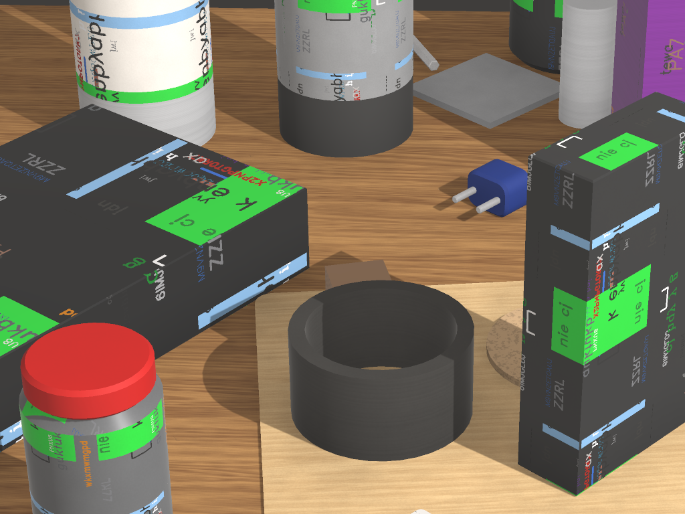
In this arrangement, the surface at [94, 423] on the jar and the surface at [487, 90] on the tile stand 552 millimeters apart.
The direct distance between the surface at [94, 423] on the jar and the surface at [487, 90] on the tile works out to 552 millimeters.
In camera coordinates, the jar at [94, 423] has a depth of 820 millimeters.
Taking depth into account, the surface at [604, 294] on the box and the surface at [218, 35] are 598 millimeters apart.
